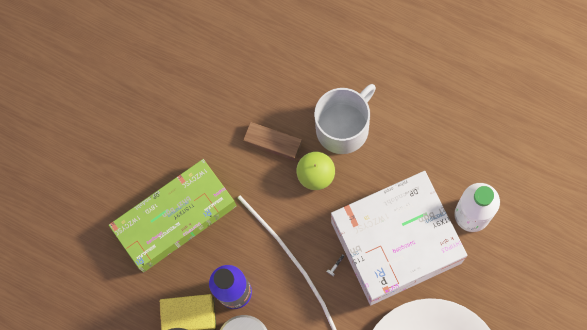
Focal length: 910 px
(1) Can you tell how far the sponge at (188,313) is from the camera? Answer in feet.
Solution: Approx. 4.9 feet.
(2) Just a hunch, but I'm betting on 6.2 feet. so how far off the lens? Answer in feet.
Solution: Approx. 4.9 feet.
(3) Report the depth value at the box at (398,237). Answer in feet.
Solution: Approx. 4.8 feet.
